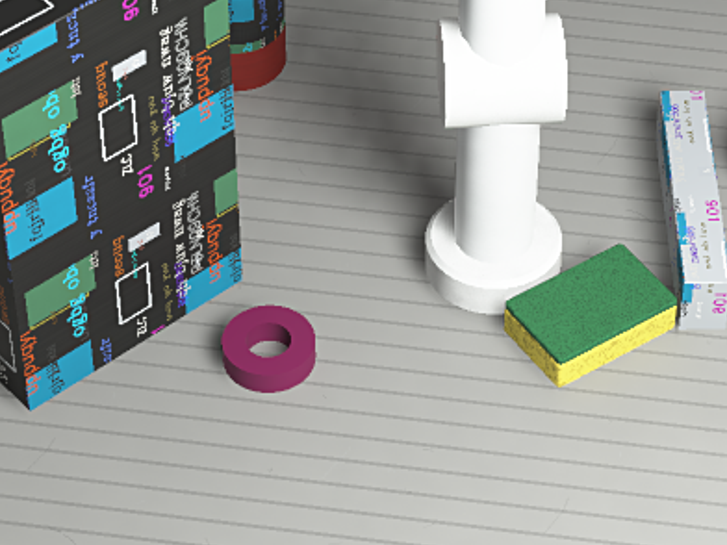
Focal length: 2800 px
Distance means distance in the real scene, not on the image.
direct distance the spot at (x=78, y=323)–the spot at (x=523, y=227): 0.3 meters
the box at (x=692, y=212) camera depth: 2 meters
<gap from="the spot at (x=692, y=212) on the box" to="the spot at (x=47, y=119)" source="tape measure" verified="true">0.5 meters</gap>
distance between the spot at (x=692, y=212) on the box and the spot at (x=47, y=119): 0.5 meters
